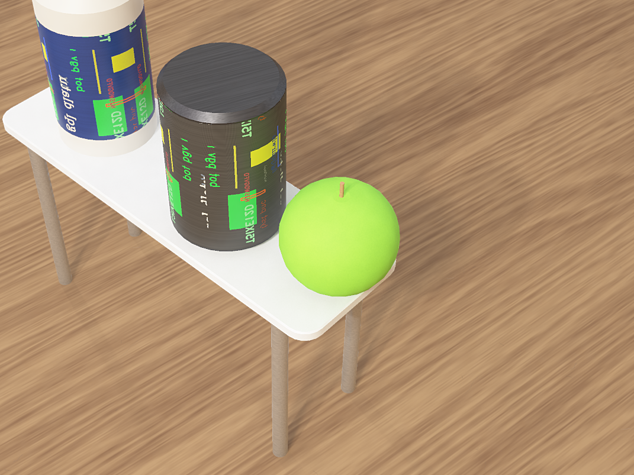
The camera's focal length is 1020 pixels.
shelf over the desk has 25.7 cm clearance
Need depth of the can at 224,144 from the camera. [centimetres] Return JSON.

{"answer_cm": 57.1}

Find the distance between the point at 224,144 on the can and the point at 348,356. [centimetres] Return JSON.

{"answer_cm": 22}

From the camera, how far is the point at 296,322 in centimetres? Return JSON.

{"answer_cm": 60}

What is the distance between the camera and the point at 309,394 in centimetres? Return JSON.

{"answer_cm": 75.6}

